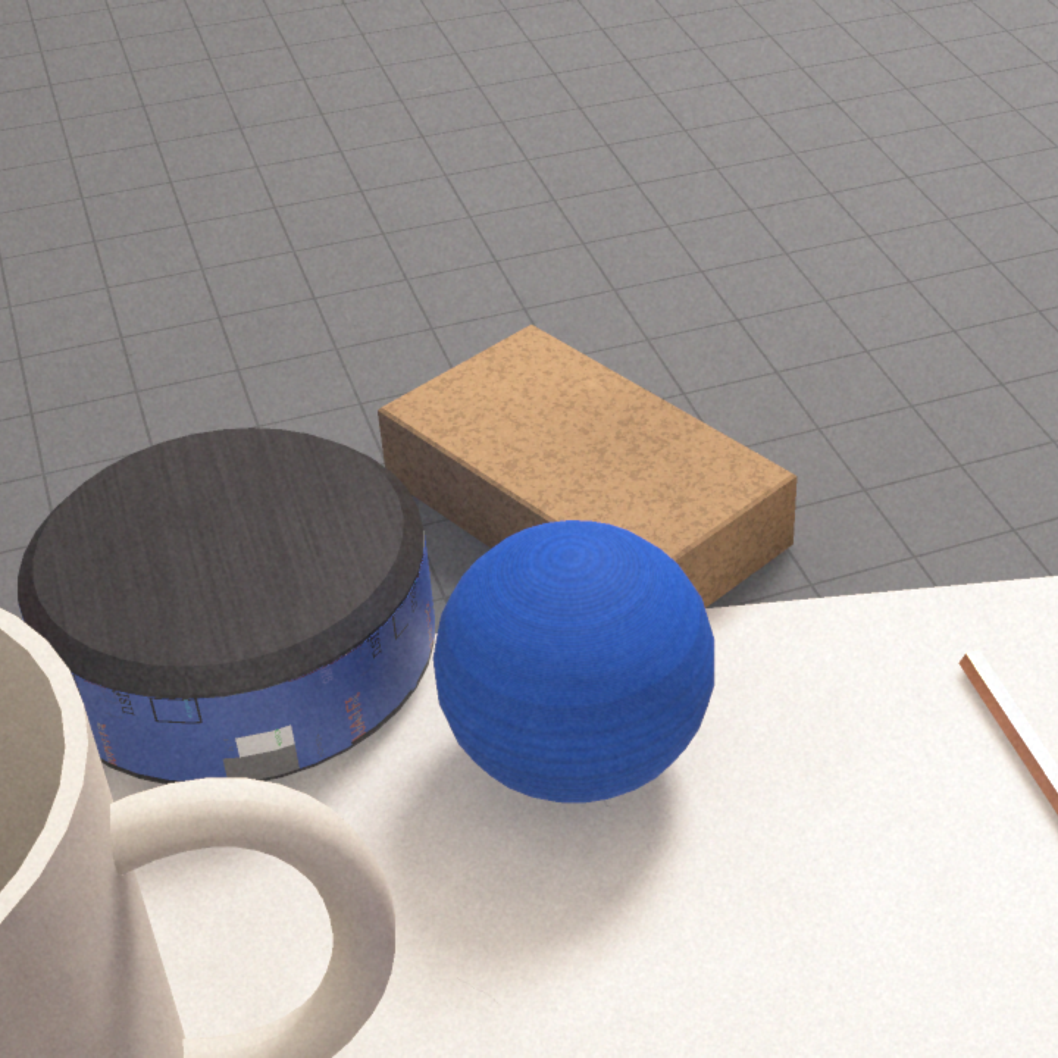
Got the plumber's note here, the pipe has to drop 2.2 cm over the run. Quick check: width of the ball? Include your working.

Depth: about 35.1 cm
Endpoints: (434, 661), (714, 661)
Apparent size = 714 - 434 = 280 px
Focal length: about 1800 px
Real size = depth * apparent size / focal length = 35.1 * 280 / 1800 = 5.5 cm
